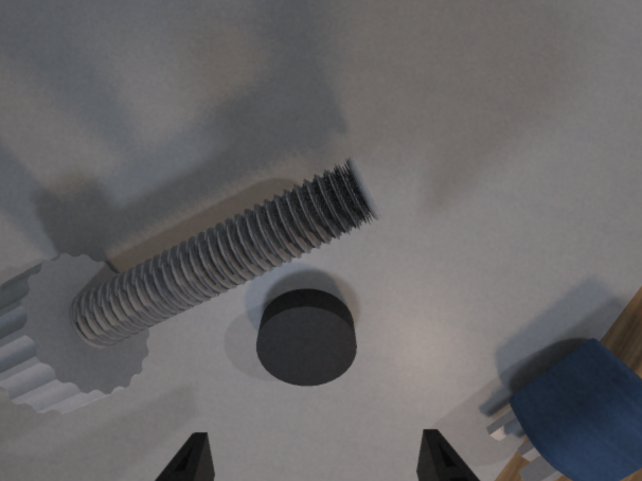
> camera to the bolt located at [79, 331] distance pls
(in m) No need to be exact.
0.12 m
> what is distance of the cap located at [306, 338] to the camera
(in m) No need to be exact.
0.15 m
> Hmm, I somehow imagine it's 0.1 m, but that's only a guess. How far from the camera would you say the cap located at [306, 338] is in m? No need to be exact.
0.15 m
